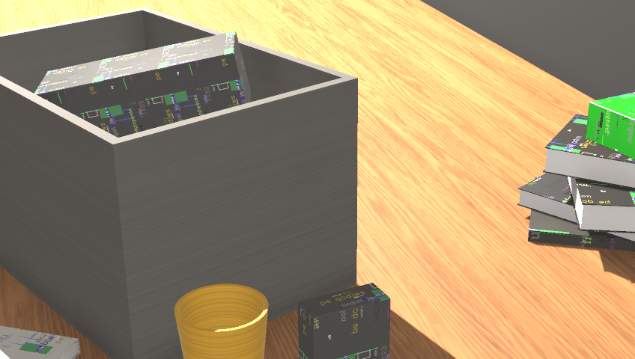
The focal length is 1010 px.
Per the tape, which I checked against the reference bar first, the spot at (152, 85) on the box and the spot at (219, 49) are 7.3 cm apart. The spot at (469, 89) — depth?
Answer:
162.4 cm
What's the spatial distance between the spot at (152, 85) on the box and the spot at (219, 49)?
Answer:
7.3 cm
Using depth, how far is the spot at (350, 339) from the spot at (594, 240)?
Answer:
38.7 cm
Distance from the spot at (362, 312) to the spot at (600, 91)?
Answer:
85.3 cm
